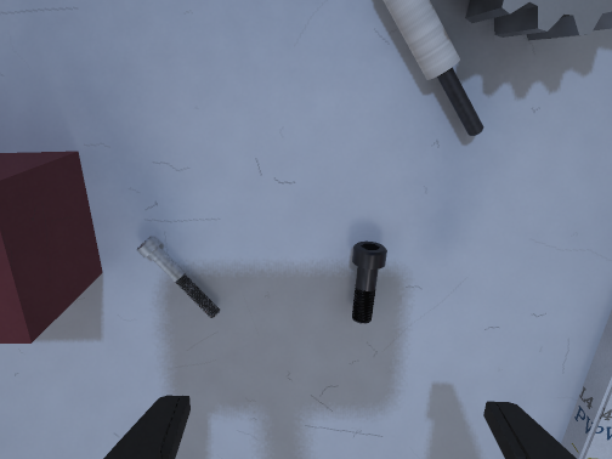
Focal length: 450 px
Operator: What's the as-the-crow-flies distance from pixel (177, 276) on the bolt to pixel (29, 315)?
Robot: roughly 3.8cm
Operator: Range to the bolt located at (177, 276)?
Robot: roughly 12.8cm
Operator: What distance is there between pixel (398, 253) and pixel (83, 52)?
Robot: roughly 9.8cm
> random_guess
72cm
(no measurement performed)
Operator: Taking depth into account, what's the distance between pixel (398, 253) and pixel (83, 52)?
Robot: roughly 9.8cm
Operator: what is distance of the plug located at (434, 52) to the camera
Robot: roughly 10.4cm
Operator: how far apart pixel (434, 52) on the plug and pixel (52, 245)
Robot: roughly 10.1cm
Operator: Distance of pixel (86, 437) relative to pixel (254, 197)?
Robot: roughly 10.6cm
